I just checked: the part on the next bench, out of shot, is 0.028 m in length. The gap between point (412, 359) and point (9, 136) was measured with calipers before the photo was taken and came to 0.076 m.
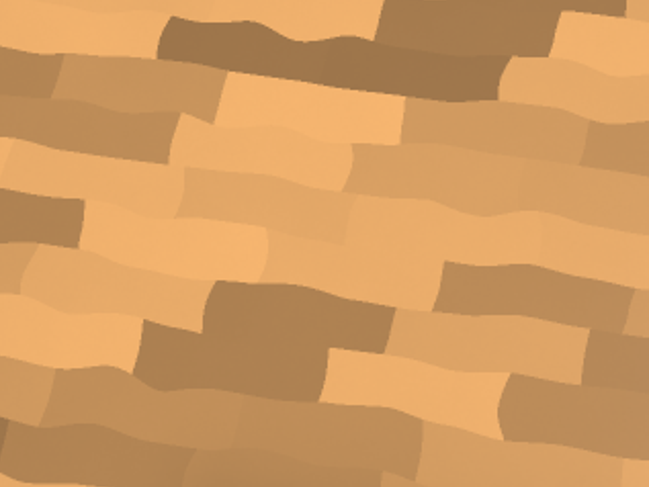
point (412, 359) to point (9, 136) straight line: 0.076 m
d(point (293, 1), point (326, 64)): 0.013 m
